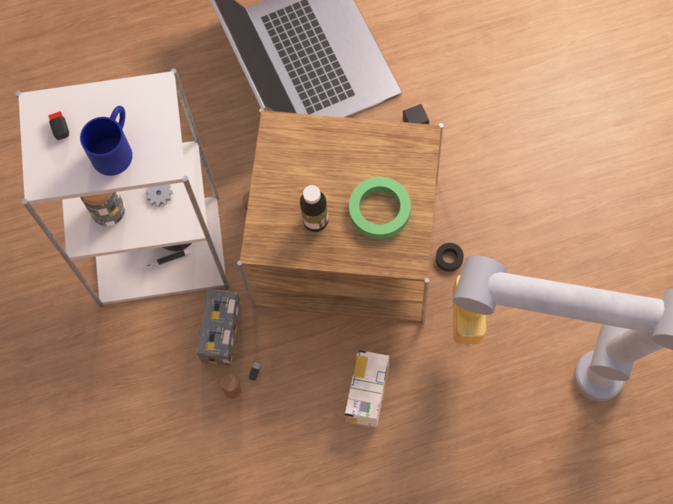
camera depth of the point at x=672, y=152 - 2.62m.
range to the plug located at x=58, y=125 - 2.04m.
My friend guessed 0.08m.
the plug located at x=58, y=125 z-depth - 2.04m.
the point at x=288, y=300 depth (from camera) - 2.53m.
